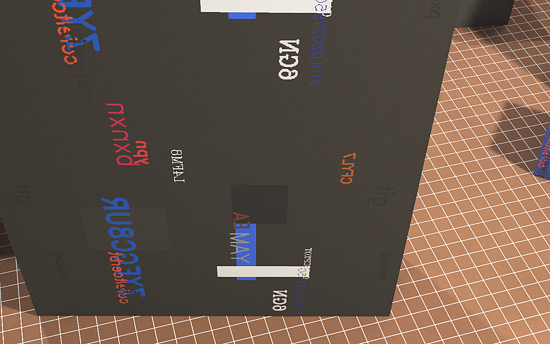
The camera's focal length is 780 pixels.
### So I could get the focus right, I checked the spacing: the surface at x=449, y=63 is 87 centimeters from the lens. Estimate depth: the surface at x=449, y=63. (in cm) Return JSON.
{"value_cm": 87}

